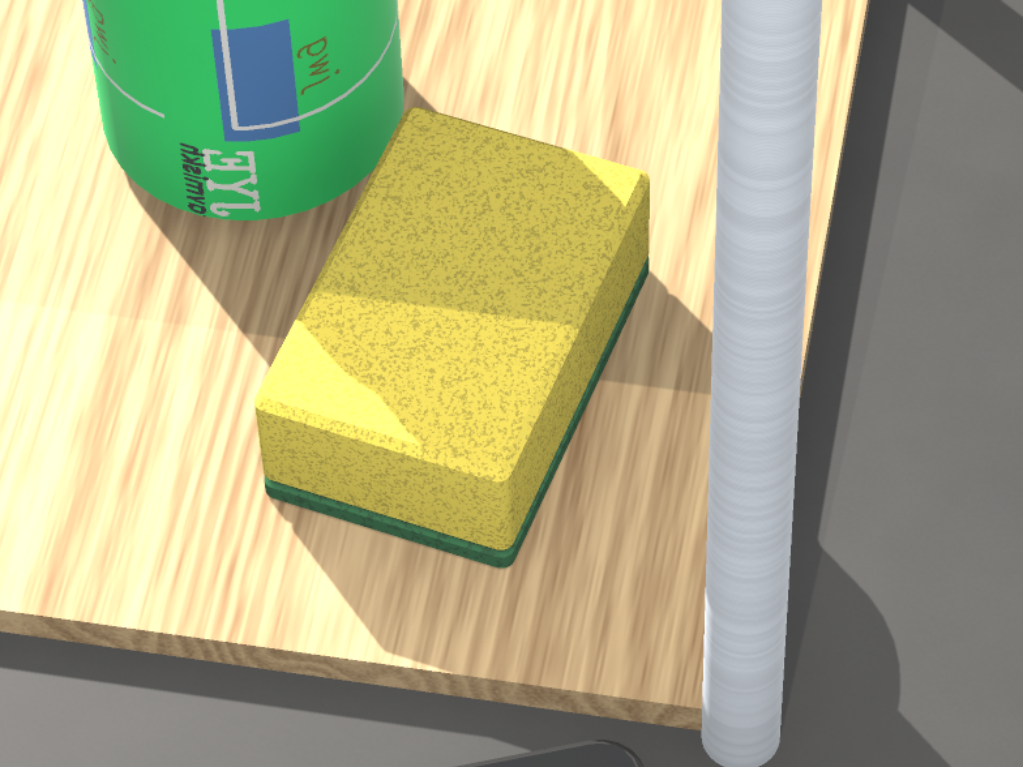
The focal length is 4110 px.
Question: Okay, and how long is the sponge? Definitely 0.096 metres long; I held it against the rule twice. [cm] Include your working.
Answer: Physical span = 9.6 cm (your figure)
Answer: 9.6 cm
